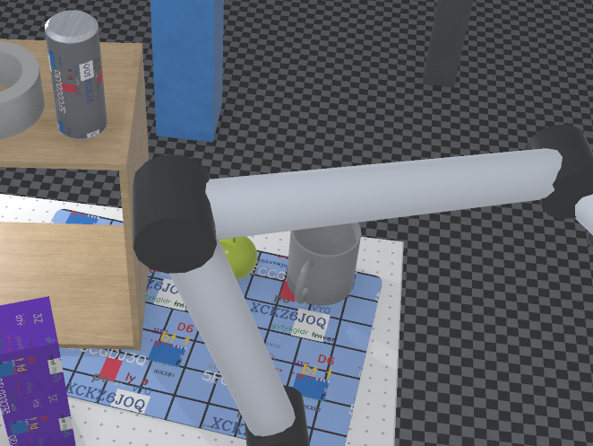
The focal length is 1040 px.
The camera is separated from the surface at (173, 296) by 1.383 m.
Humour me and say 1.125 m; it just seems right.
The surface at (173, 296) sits 1.383 m from the camera.
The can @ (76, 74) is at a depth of 1.041 m.
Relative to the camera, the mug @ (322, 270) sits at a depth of 1.339 m.
